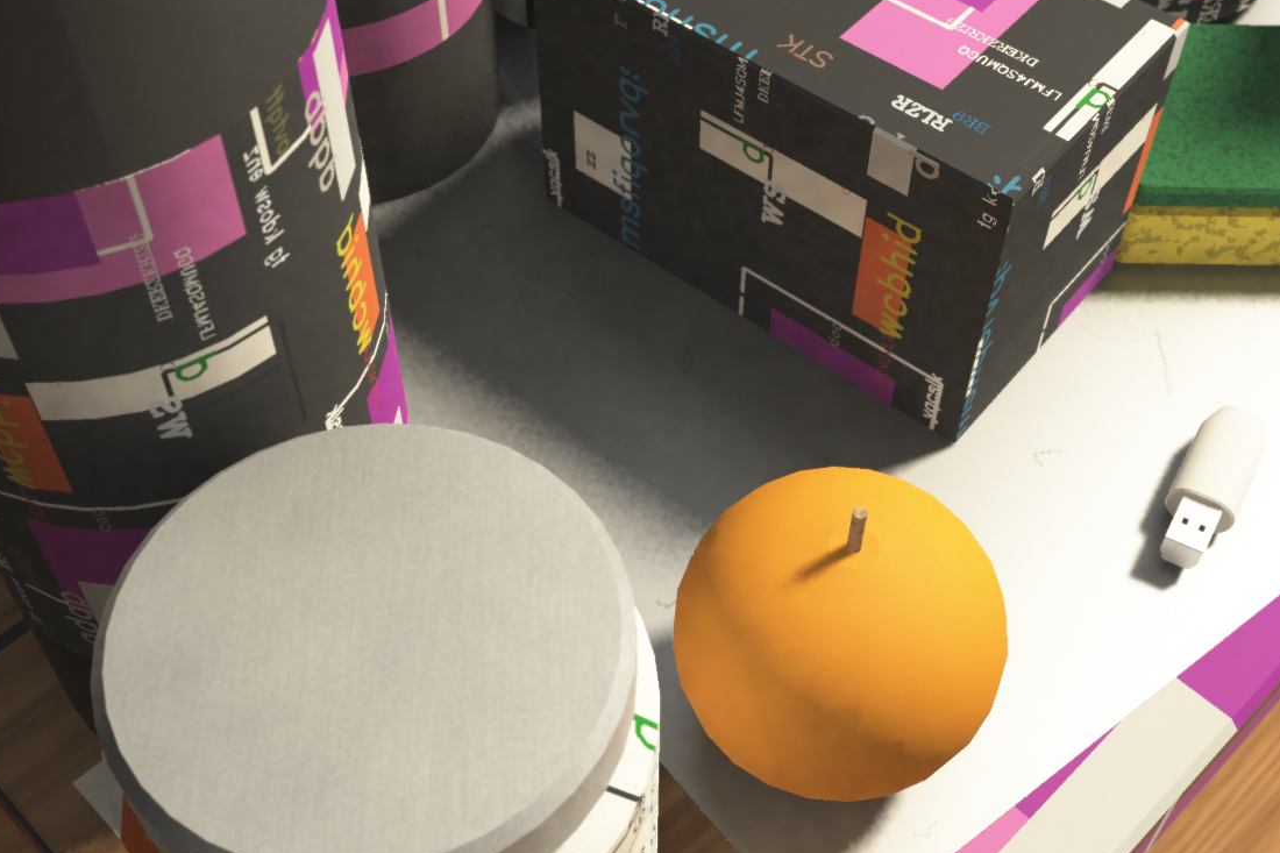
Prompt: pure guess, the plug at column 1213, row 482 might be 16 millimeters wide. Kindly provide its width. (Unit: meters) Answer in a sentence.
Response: The width across the plug at column 1213, row 482 works out to 0.014 m.

